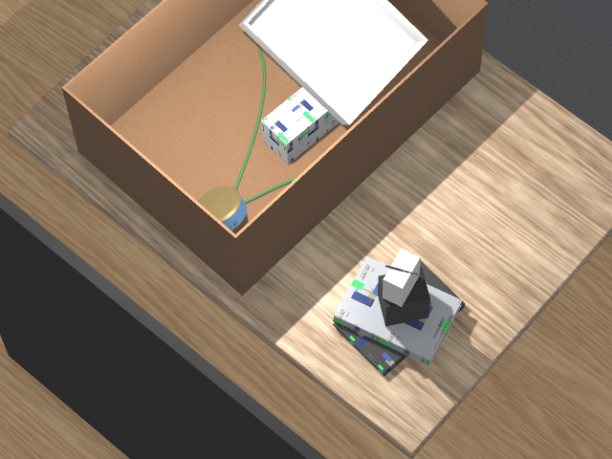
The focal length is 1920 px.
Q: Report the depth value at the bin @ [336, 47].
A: about 3.28 metres
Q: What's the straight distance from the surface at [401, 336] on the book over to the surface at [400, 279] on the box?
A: about 0.15 metres
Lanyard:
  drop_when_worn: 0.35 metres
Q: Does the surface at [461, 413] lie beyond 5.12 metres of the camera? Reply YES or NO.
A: NO
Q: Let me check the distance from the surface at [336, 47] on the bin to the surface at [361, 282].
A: about 0.41 metres
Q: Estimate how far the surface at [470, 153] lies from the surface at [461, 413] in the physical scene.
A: about 0.79 metres
